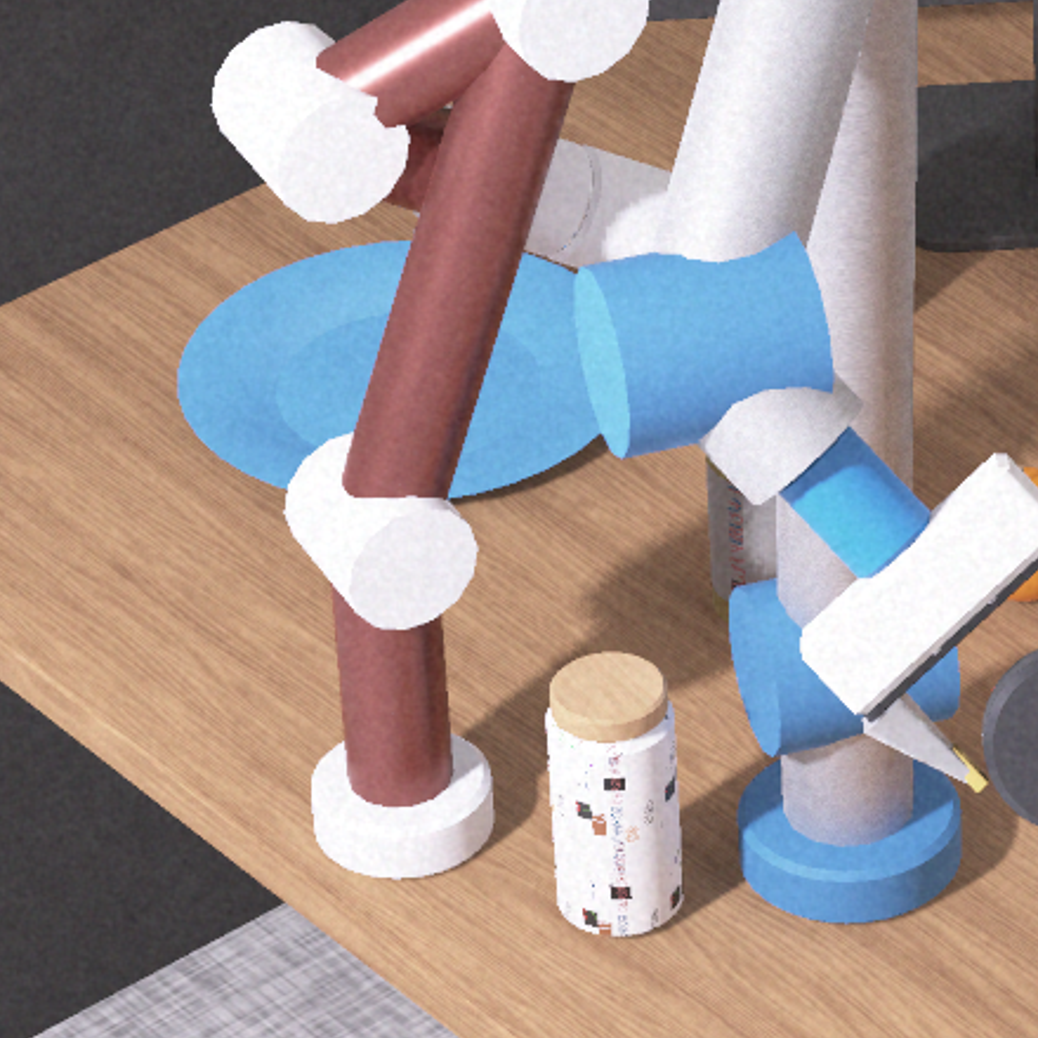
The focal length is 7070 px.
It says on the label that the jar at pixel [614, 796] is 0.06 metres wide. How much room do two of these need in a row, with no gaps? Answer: 0.12 metres.
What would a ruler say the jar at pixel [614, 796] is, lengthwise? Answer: 0.14 metres.
